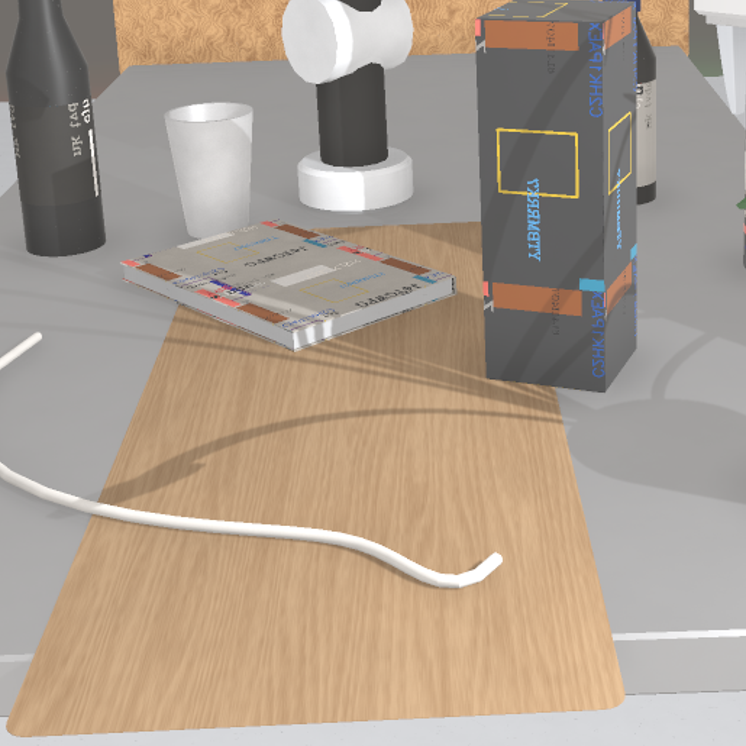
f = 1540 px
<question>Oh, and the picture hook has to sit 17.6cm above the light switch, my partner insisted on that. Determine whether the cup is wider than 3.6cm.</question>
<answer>yes</answer>
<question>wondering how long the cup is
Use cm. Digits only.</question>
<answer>10.5</answer>
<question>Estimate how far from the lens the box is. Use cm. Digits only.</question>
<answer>85.1</answer>
